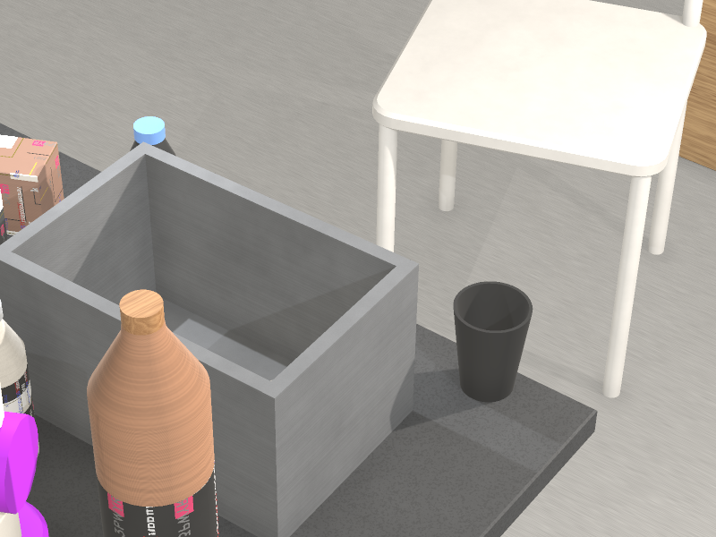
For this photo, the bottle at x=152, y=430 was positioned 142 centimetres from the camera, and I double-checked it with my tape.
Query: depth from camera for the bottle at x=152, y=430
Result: The bottle at x=152, y=430 sits 142 centimetres from the camera.
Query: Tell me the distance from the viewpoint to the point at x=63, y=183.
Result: In camera coordinates, the point at x=63, y=183 has a depth of 212 centimetres.
